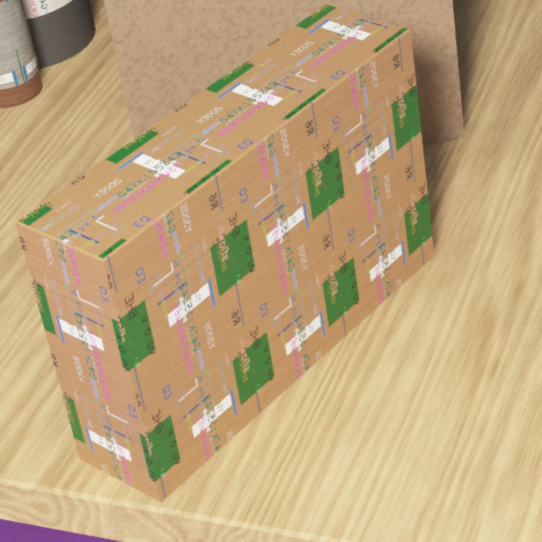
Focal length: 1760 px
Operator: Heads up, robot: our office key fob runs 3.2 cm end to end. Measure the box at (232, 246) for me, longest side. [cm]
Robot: roughly 23.6 centimetres
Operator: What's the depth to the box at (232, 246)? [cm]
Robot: roughly 84.6 centimetres
